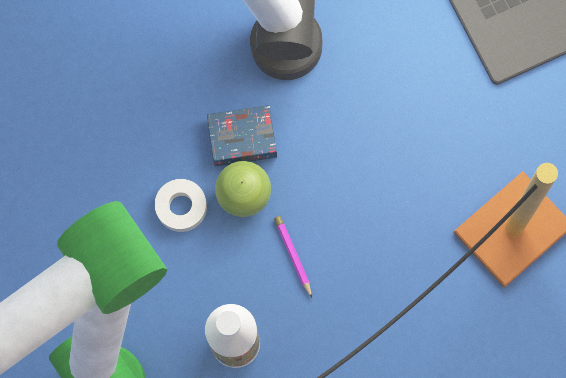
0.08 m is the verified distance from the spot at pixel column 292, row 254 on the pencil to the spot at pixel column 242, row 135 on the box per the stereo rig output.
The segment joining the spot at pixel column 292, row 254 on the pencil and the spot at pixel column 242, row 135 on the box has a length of 0.08 m.
